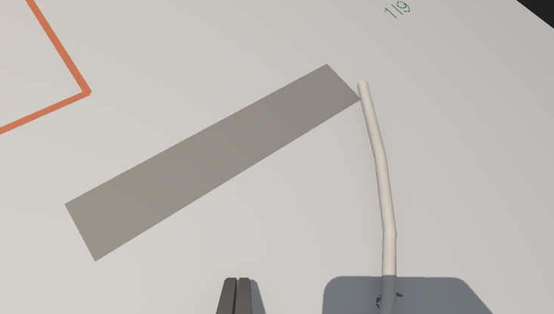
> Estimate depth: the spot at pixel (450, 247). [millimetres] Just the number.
150
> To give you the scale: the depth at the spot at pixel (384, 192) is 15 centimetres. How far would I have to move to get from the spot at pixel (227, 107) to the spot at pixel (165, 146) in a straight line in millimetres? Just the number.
33
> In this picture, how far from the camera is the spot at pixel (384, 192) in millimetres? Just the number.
150
